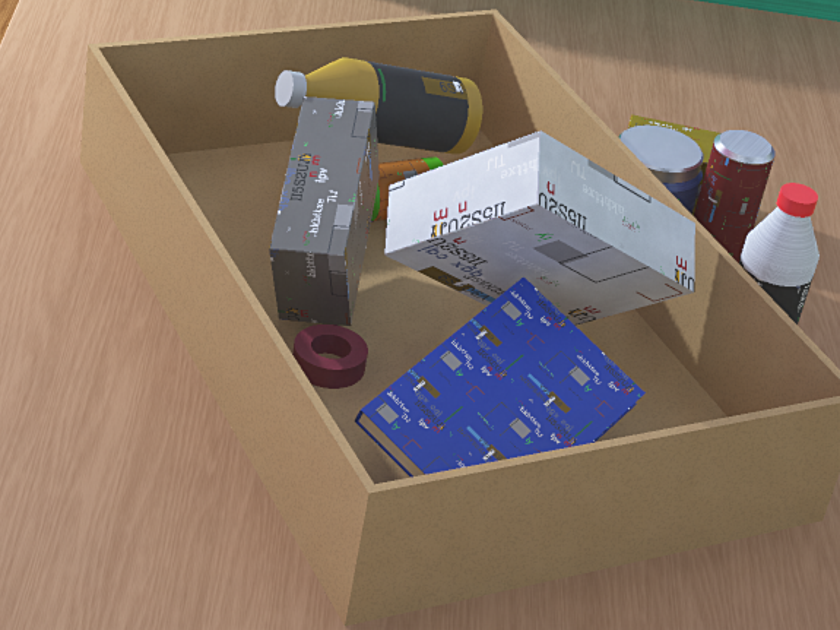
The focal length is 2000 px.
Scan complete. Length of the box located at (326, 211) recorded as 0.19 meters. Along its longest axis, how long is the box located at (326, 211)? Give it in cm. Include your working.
True size ≈ 19.0 cm (from the question)
No estimate is needed, so the answer is 19.0 cm.
